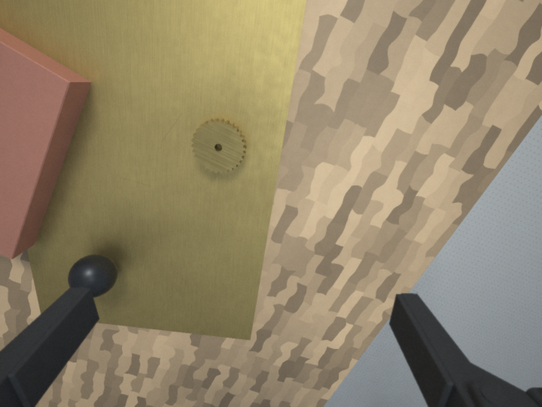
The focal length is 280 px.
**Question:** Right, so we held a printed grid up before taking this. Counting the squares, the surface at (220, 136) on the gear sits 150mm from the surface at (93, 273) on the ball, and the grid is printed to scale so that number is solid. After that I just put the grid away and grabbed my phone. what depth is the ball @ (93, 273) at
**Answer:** The depth is 227mm.

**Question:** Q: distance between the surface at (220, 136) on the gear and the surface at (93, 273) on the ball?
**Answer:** It comes to 150mm.

